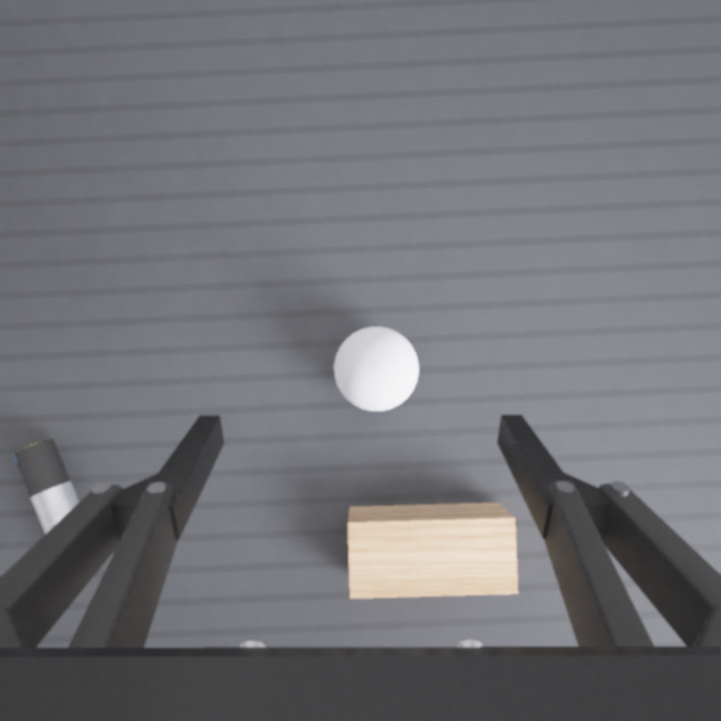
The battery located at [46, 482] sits 233 millimeters from the camera.
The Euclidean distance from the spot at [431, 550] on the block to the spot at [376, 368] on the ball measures 90 millimeters.
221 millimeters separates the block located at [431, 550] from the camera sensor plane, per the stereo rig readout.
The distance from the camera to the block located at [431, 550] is 221 millimeters.
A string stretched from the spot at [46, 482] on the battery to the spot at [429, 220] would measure 236 millimeters.
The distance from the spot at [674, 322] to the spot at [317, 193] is 202 millimeters.
